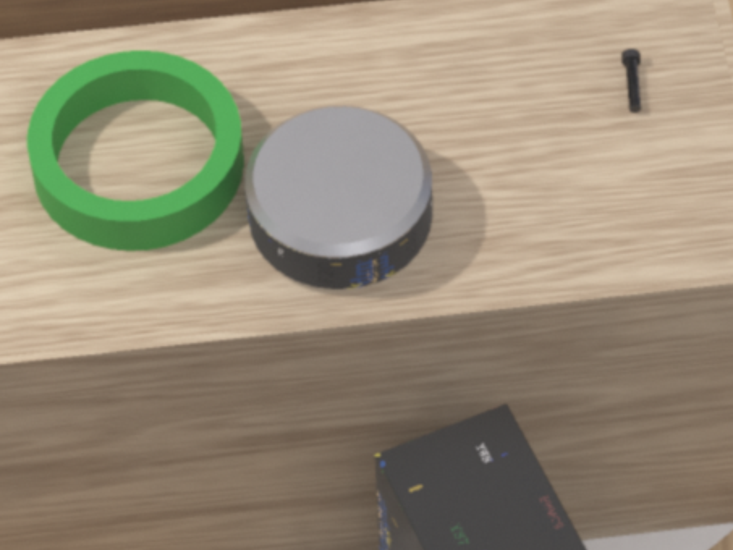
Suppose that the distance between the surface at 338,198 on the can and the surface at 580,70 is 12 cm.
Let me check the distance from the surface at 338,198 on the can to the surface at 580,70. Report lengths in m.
0.12 metres
